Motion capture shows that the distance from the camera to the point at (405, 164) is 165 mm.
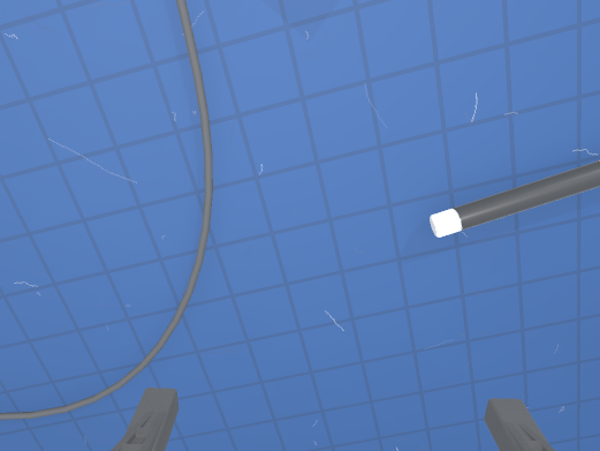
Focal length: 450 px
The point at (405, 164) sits 165 mm from the camera.
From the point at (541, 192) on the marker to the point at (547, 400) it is 106 mm.
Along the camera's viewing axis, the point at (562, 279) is 185 mm out.
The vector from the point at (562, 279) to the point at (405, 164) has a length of 82 mm.
